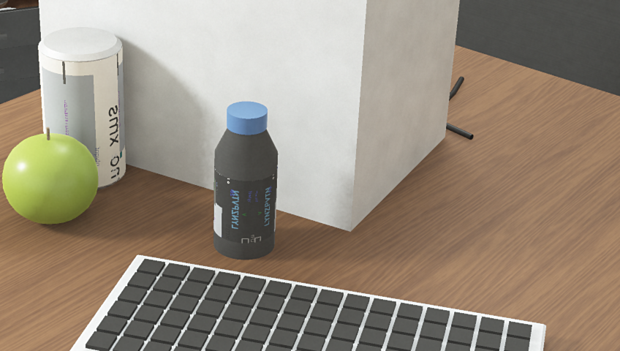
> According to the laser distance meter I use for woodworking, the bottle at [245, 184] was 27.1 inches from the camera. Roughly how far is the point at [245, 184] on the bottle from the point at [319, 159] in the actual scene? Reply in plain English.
The segment joining the point at [245, 184] on the bottle and the point at [319, 159] has a length of 2.5 inches.
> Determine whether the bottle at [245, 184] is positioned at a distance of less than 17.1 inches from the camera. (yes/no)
No.
